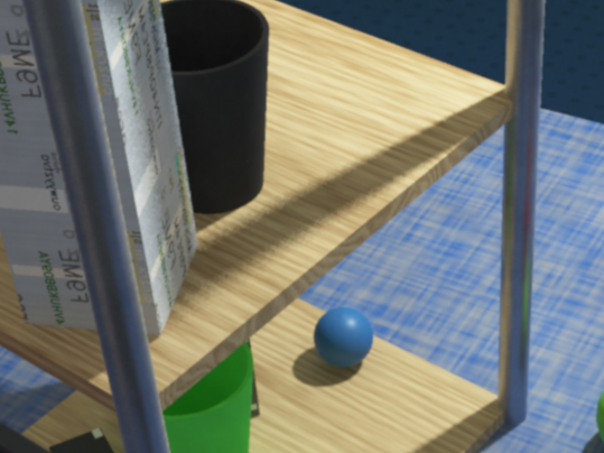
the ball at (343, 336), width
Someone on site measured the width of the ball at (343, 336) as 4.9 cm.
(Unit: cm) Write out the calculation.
Real size = 4.9 cm (given)
Answer: 4.9 cm
